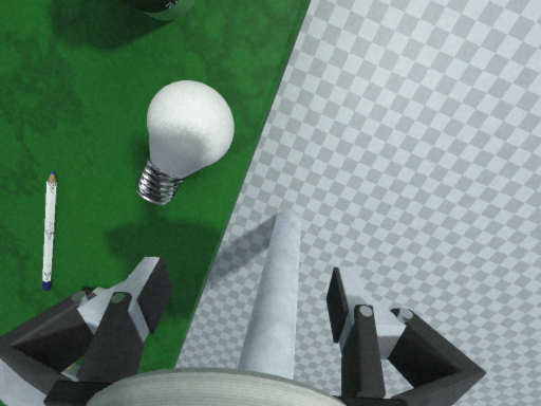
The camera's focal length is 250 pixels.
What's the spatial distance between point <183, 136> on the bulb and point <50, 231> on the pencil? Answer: 191 mm
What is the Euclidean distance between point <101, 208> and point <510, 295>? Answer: 1262 mm
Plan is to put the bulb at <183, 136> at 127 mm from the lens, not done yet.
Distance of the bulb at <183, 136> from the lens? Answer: 133 mm
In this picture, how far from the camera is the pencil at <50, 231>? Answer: 228 mm
